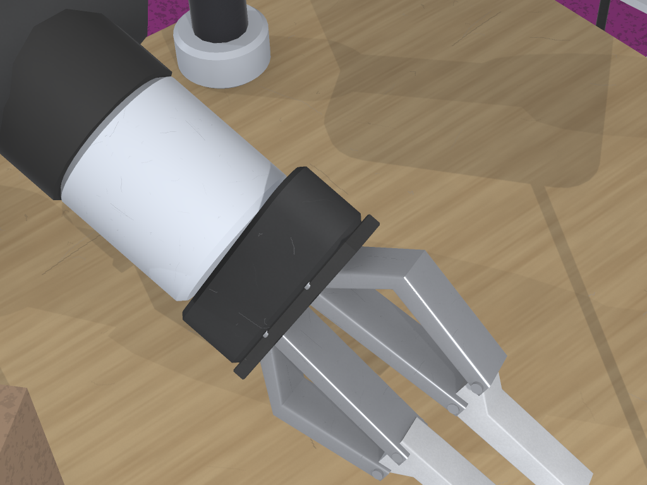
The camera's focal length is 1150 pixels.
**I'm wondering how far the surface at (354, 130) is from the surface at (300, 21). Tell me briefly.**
approx 5.4 inches

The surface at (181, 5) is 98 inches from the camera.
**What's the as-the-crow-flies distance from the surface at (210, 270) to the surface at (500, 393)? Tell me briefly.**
4.7 inches

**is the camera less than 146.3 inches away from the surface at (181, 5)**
Yep.

